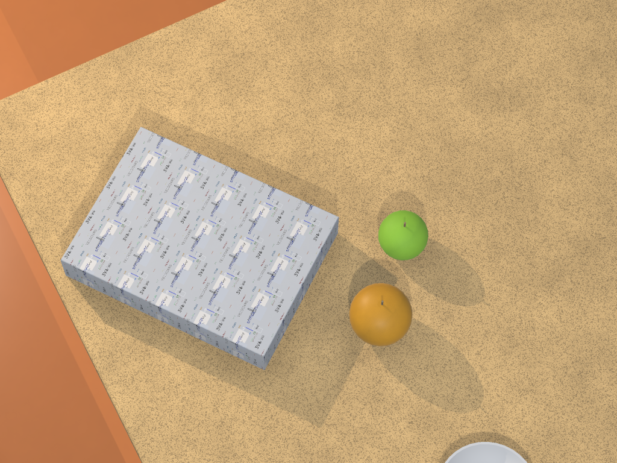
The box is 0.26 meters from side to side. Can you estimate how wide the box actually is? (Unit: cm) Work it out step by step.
Real span = 26.0 cm (from the question)
There's nothing to calculate: the width is 26.0 cm.
